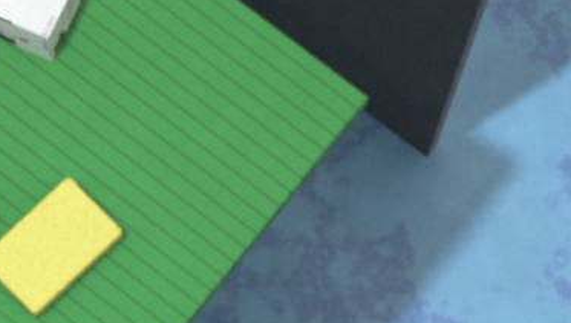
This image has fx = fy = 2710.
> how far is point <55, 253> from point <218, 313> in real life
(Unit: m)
0.85 m
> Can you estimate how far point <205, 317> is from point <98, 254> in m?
0.84 m
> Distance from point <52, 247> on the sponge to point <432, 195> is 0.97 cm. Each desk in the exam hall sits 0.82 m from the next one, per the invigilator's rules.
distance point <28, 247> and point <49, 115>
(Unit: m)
0.14 m
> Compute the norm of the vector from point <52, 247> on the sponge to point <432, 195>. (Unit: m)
That 0.97 cm doesn't fit this picture. I'd estimate 0.97 m.
